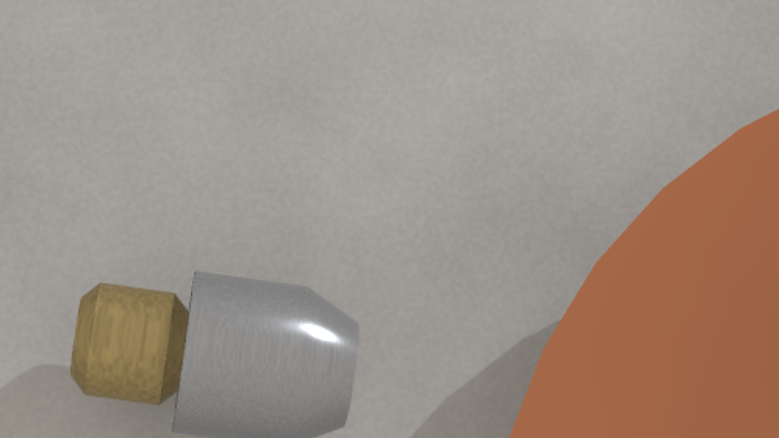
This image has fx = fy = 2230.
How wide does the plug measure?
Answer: 0.02 m
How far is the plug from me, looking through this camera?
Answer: 0.276 m
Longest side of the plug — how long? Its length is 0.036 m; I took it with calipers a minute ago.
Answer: 0.036 m
